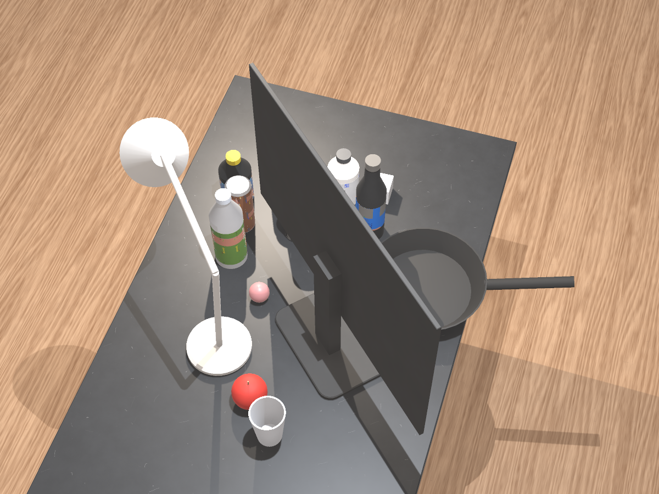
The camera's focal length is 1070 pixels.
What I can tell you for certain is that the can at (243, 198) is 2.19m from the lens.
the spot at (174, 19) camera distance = 3.8m
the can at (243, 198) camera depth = 2.19m
